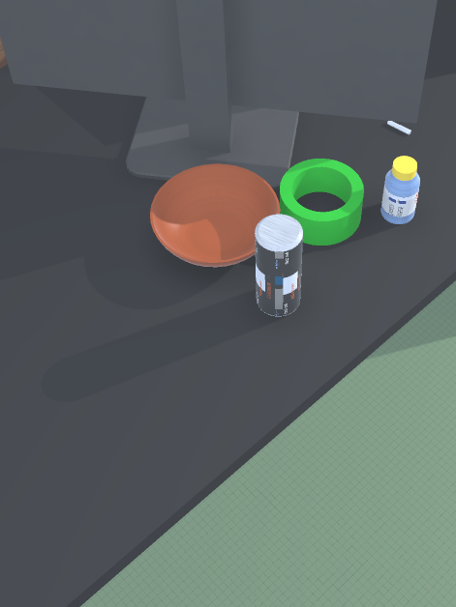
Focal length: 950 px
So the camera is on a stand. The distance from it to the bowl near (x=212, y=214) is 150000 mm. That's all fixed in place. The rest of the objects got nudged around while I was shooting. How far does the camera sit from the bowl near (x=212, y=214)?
That 150000 mm doesn't fit this picture. I'd estimate 1228 mm.
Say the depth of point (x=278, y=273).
1062 mm.
